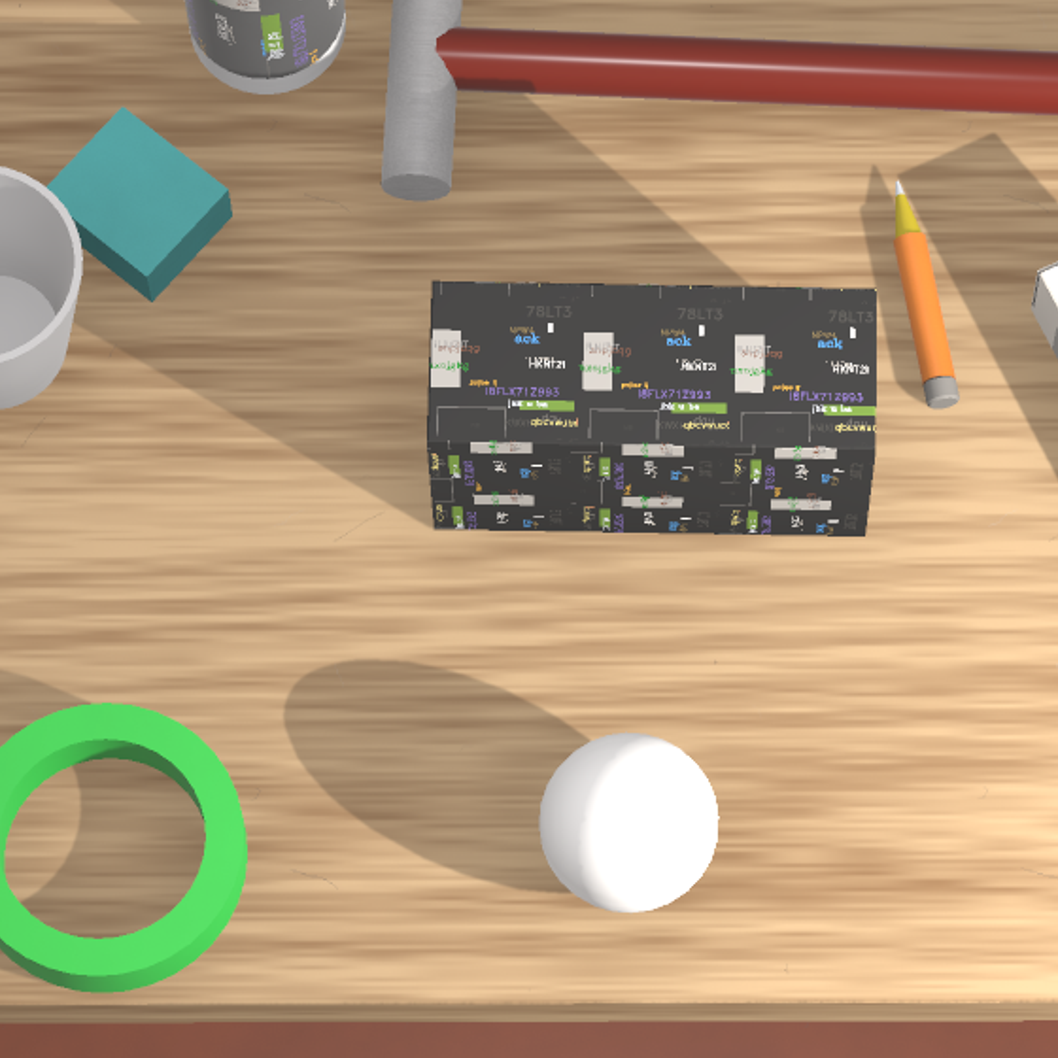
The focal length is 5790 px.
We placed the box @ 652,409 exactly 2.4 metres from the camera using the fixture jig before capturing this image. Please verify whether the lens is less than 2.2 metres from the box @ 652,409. no
